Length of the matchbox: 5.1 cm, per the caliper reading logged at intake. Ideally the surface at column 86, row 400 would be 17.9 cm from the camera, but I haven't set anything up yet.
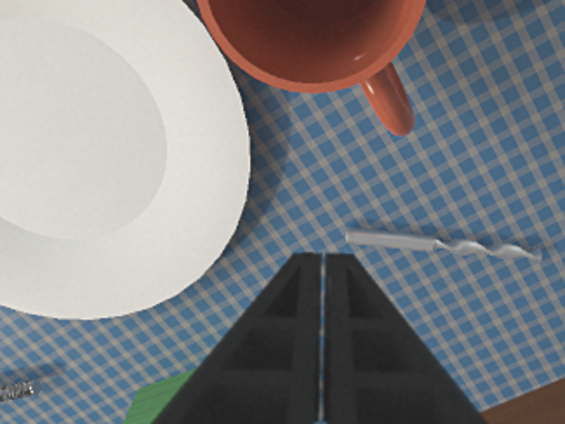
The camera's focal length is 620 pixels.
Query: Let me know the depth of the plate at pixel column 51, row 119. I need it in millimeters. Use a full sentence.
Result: The plate at pixel column 51, row 119 sits 320 mm from the camera.
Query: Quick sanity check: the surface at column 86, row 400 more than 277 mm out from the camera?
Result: yes
